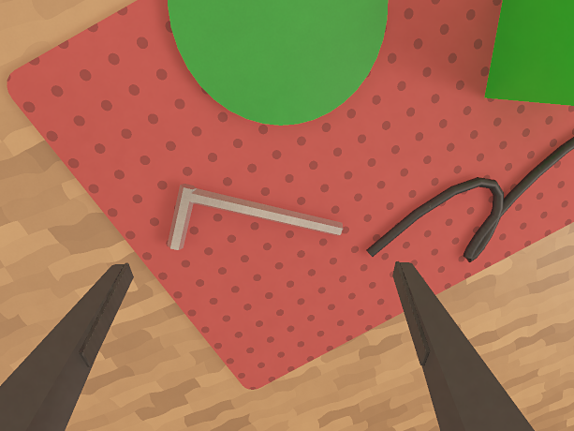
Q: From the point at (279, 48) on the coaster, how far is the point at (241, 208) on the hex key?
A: Roughly 75 mm
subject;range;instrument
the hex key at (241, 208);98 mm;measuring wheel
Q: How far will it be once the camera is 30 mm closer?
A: 68 mm
